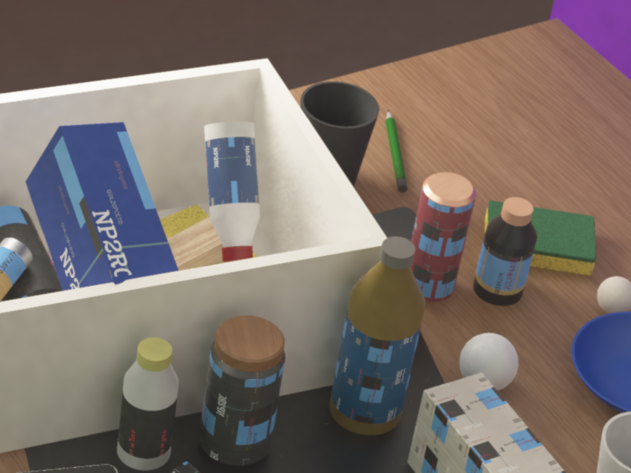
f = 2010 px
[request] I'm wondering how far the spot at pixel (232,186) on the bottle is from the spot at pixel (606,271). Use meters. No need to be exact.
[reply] 0.4 meters.
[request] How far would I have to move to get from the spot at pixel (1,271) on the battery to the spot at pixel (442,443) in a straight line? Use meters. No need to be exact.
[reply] 0.4 meters.
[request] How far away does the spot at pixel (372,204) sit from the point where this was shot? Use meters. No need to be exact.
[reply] 2.2 meters.
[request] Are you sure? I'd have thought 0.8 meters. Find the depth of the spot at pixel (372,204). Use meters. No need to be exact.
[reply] 2.2 meters.
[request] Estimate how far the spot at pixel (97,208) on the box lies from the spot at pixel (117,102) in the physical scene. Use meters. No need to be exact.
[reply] 0.2 meters.
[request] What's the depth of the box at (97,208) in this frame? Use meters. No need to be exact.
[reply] 1.8 meters.
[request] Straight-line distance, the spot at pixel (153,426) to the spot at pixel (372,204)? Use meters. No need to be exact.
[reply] 0.5 meters.
